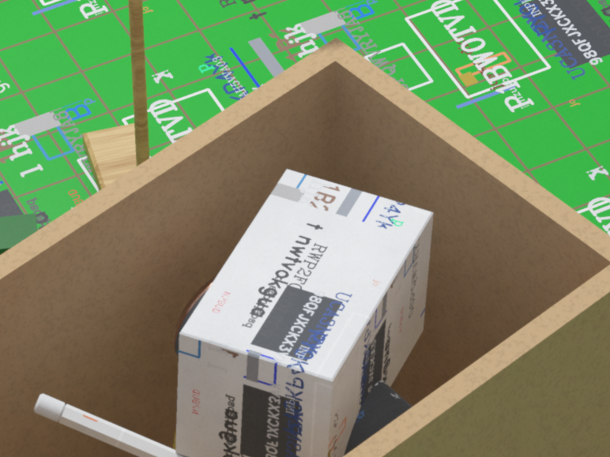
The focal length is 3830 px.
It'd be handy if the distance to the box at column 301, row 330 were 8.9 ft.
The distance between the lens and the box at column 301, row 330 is 5.4 ft.
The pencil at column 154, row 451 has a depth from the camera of 5.6 ft.
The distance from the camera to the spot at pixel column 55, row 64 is 6.9 ft.
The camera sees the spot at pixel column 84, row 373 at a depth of 5.8 ft.
